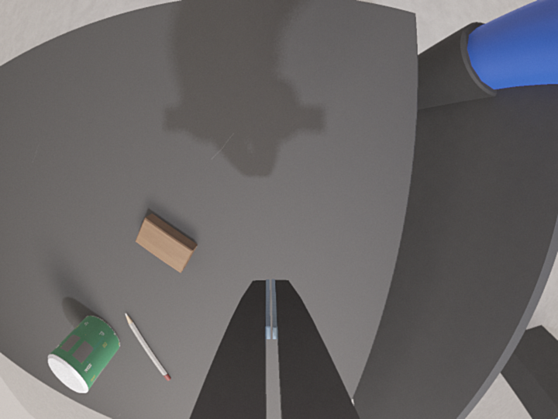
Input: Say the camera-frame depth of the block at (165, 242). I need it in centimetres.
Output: 26.1
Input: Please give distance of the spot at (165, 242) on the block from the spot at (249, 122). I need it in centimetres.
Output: 15.1
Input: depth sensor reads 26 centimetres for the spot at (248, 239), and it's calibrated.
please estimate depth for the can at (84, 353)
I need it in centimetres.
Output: 23.8
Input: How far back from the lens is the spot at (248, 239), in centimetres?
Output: 26
